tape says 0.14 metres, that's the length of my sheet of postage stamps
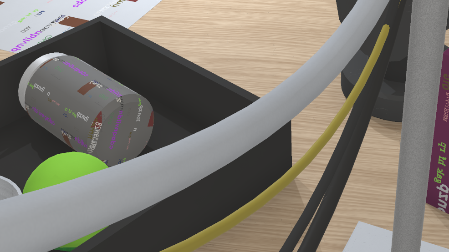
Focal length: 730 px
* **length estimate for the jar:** 0.152 metres
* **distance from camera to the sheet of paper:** 1.049 metres
